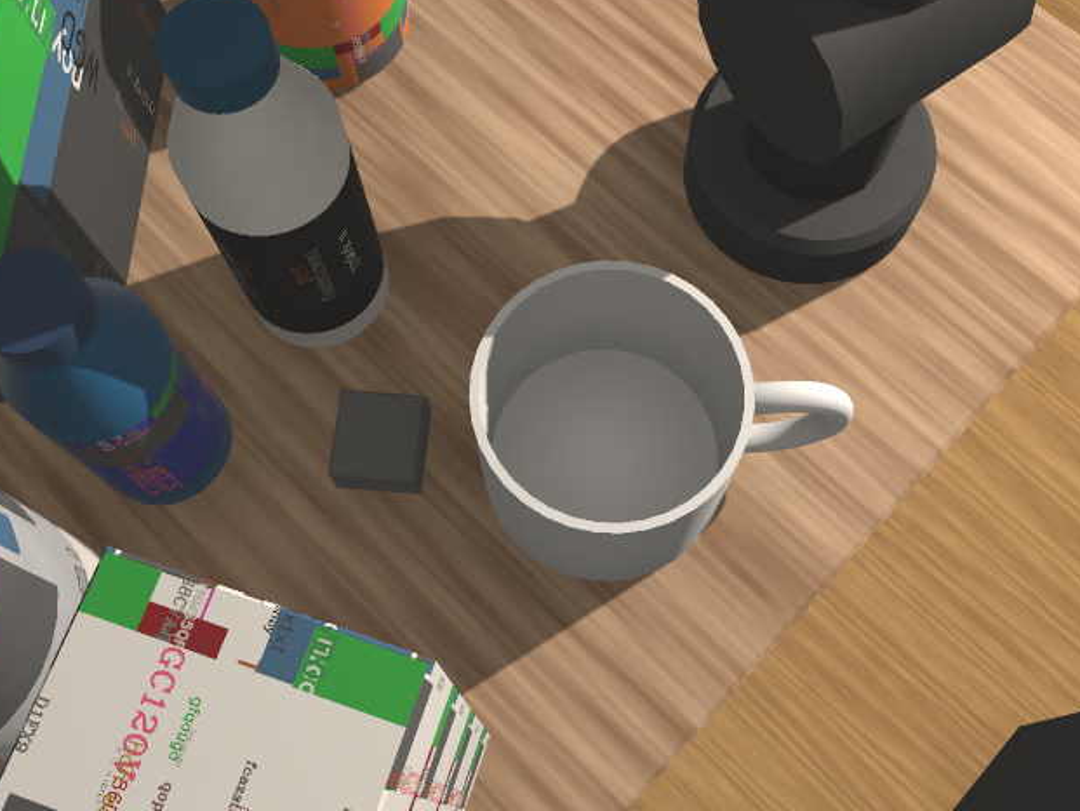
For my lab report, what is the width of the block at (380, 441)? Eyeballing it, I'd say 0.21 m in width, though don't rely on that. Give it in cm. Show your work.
Depth ≈ 45.7 cm
Endpoints: (335, 437), (427, 445)
Size in the image = √((427 − 335)² + (445 − 437)²) = 92 px
Focal length ≈ 1340 px
Real size = depth × size in the image ÷ focal length = 45.7 × 92 ÷ 1340 = 3.1 cm
